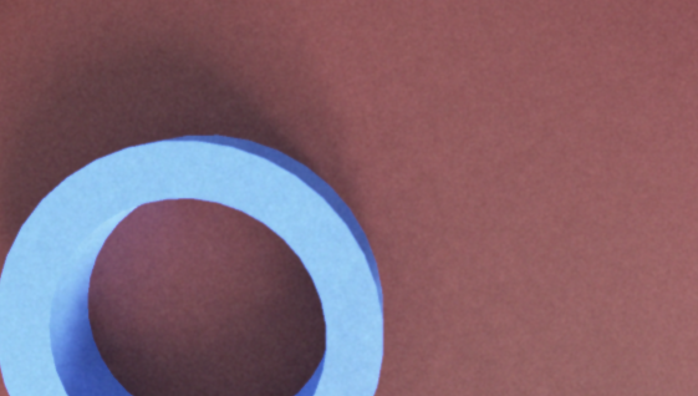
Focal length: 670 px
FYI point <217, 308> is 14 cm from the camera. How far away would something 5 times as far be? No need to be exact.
70 cm

